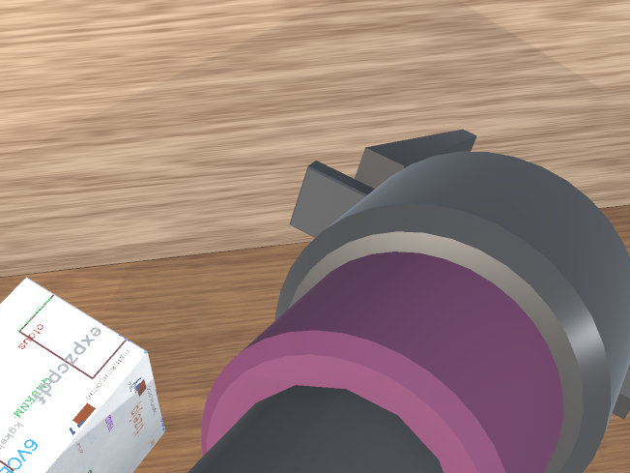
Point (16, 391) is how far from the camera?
14.8 in.
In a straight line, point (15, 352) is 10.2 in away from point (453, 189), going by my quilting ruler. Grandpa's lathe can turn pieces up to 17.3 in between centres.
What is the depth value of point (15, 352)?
16.2 in.
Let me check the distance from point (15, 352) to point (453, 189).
10.2 in.
